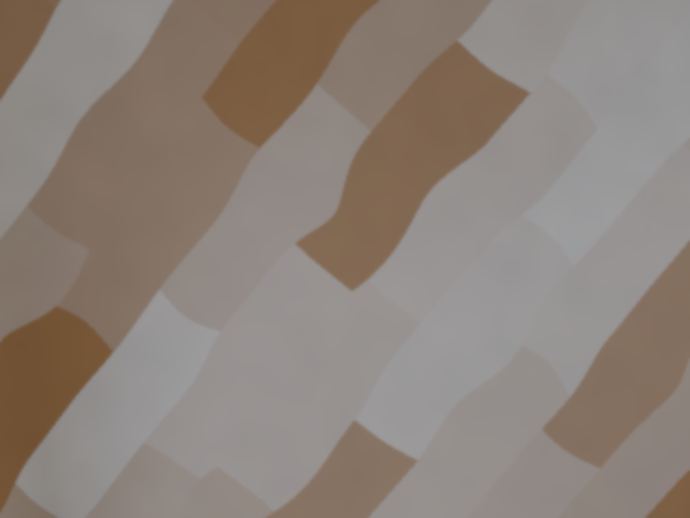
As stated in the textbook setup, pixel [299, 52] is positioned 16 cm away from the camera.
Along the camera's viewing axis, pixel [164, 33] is 16 cm out.
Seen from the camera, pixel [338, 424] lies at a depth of 16.9 cm.
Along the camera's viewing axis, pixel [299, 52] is 16 cm out.
